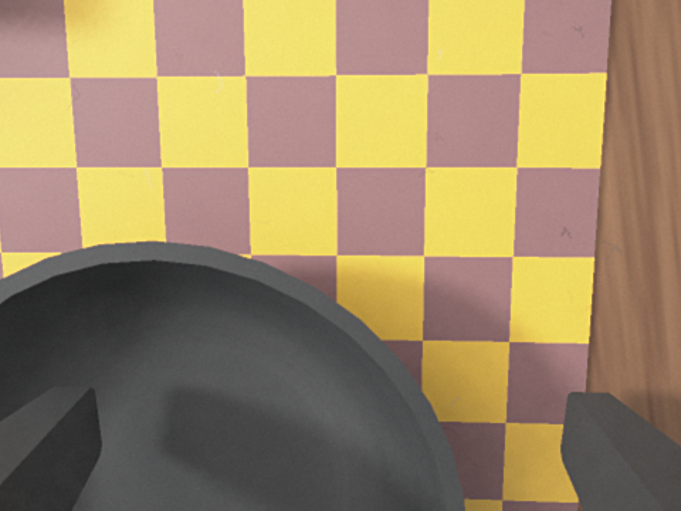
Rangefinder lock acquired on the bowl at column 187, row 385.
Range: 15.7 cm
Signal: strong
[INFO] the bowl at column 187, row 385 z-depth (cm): 15.7
